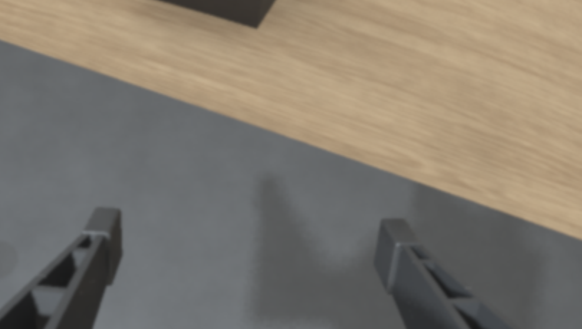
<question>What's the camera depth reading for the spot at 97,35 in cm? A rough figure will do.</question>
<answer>170 cm</answer>
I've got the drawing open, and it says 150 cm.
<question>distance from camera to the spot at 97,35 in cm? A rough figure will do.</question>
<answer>150 cm</answer>
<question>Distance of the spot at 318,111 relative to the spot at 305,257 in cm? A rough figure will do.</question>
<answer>105 cm</answer>
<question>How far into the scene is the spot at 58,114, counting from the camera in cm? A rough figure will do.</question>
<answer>47 cm</answer>
